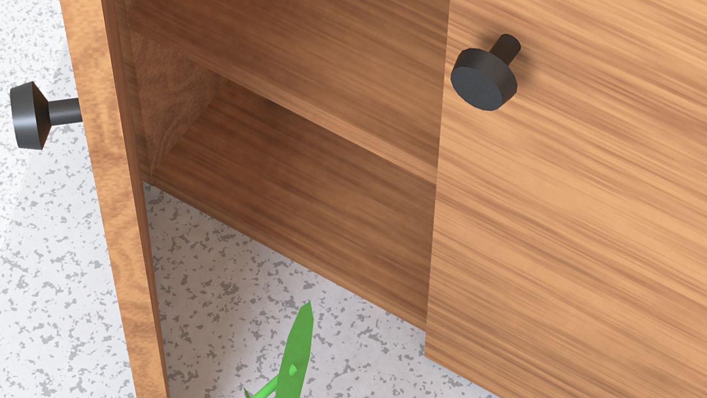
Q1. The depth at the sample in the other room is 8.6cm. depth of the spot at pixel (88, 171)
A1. 107.4cm.

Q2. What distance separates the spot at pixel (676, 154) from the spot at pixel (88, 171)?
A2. 43cm.

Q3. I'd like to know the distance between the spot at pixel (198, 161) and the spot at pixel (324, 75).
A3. 16.7cm.

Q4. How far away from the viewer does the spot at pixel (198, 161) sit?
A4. 106.1cm.

